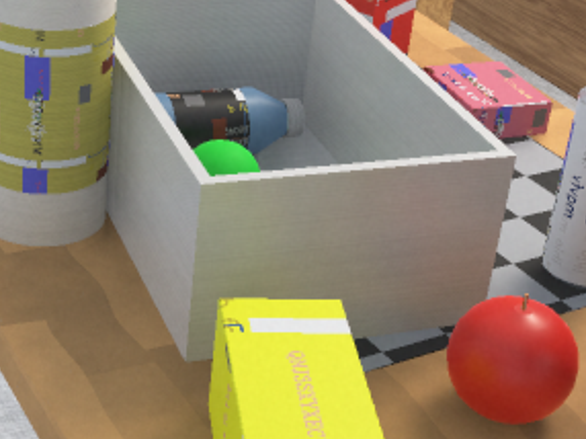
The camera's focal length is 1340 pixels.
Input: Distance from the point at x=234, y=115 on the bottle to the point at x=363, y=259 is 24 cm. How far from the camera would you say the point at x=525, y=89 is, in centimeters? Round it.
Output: 119
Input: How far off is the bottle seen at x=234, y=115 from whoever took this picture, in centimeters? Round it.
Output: 105
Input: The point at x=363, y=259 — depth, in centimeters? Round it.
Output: 85
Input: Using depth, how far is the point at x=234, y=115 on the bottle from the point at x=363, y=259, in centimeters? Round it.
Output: 24
